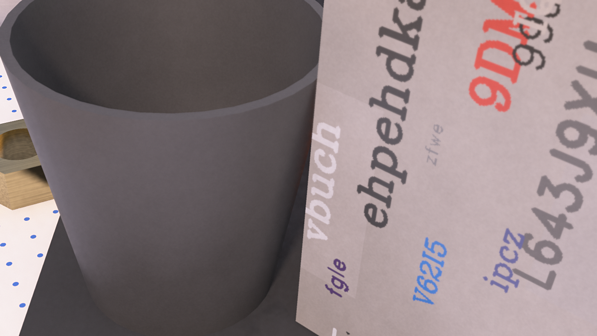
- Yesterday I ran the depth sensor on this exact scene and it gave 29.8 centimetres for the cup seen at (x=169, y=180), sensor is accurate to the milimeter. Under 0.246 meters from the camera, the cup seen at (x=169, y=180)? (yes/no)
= no
